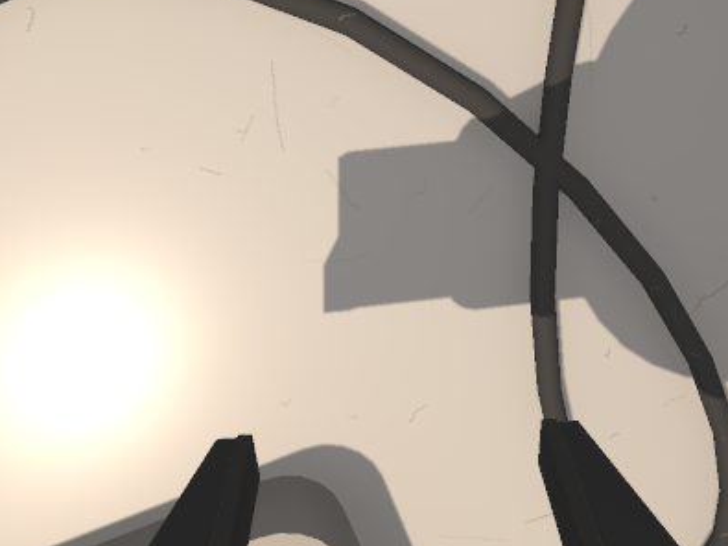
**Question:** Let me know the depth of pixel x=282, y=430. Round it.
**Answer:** roughly 15 centimeters

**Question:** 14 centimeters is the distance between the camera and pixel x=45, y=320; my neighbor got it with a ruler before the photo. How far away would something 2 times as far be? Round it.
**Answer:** 28 centimeters

